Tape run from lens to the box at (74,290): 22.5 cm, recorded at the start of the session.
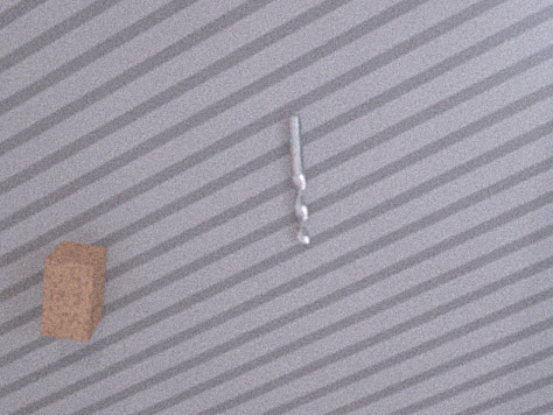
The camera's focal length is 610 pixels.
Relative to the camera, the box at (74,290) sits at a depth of 22.5 cm.
